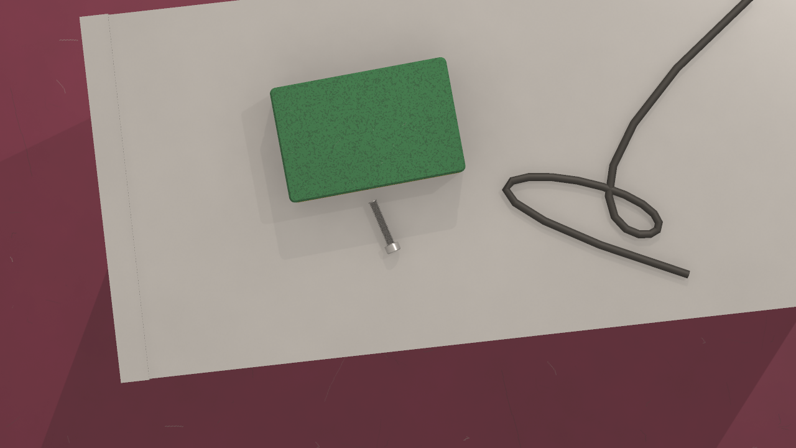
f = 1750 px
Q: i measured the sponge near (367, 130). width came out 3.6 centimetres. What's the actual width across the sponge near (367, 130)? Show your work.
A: True size = 3.6 cm (from the question)
No estimate is needed, so the answer is 3.6 cm.
